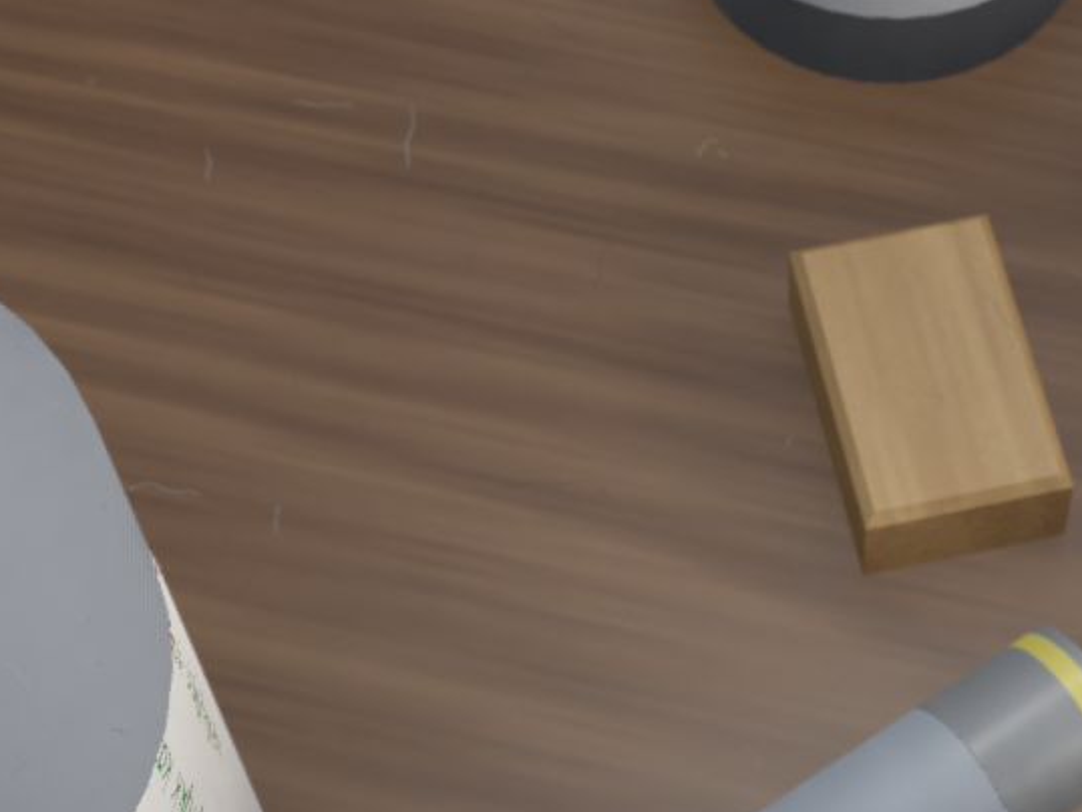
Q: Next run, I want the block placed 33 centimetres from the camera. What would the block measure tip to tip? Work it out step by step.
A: Depth ~ 36.8 cm
Edge pixels: (886, 234), (973, 552)
Apparent size = sqrt((973 - 886)**2 + (552 - 234)**2) = 330 px
Focal length ~ 2850 px
Physical size = depth * apparent size / focal length = 36.8 * 330 / 2850 = 4.3 cm
